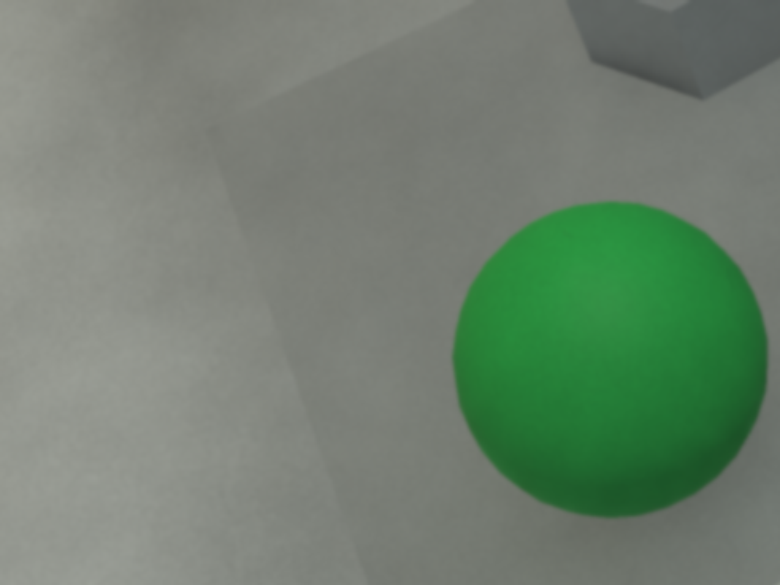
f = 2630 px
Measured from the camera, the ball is 335 mm away.
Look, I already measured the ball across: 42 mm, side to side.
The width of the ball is 42 mm.
